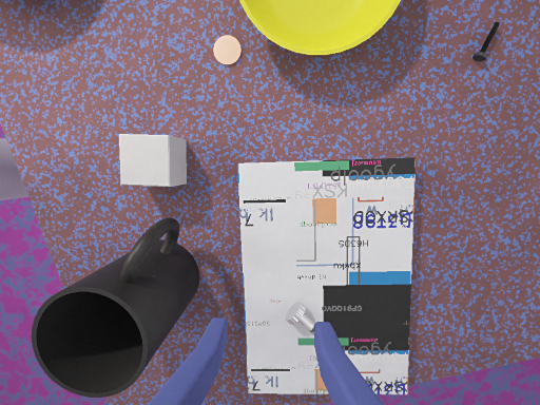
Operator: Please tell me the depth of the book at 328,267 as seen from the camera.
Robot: ~23.6 cm
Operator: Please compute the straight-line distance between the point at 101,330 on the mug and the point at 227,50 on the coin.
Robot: ~24.4 cm
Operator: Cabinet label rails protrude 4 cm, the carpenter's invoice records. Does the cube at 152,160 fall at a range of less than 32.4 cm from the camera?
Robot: yes
